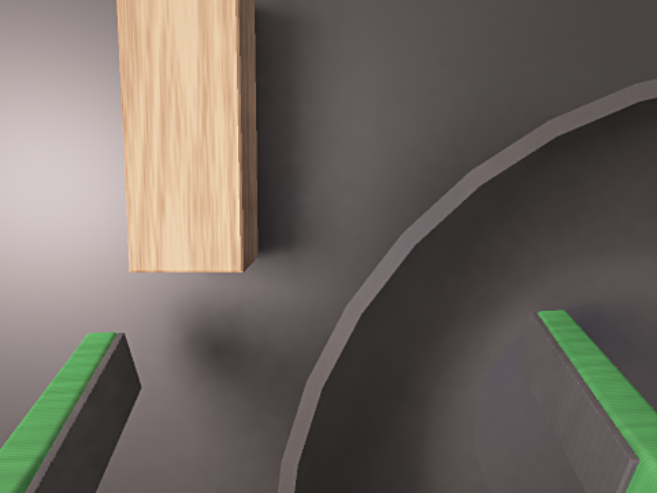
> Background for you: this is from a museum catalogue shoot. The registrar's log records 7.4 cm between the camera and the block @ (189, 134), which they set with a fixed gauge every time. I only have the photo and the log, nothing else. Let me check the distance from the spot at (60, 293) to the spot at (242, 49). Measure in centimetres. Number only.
6.2
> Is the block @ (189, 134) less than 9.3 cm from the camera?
Yep
